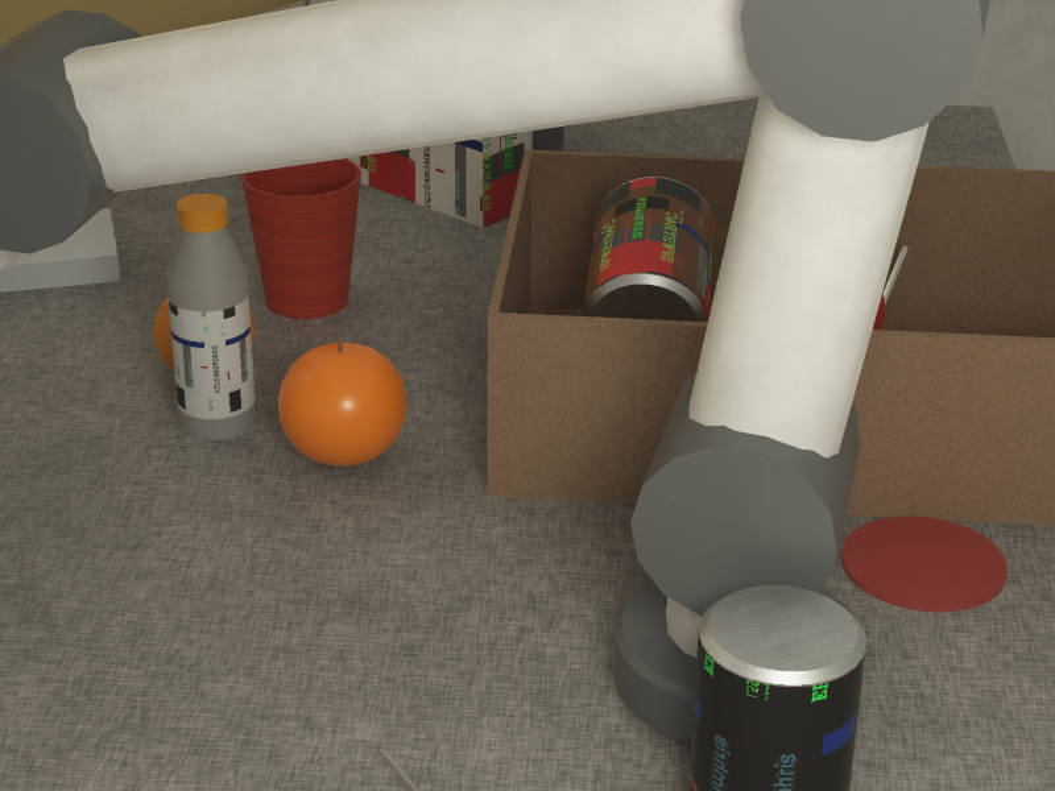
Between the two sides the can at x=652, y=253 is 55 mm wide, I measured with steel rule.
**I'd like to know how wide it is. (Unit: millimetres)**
55

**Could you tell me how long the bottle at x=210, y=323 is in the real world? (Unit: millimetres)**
120

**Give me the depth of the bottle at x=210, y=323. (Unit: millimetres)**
918

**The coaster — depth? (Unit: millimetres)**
854

